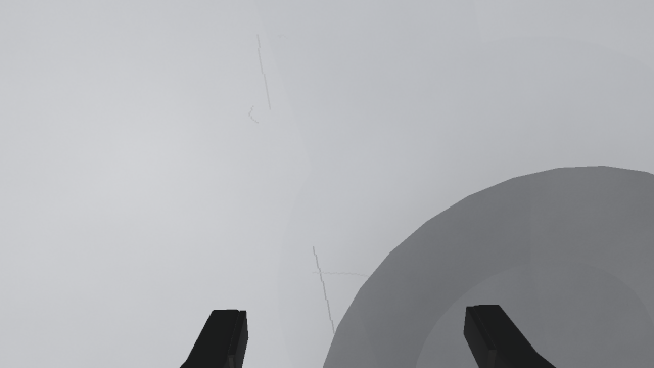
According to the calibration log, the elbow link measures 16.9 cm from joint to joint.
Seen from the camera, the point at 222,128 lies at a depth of 17.1 cm.
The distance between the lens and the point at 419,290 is 18.1 cm.
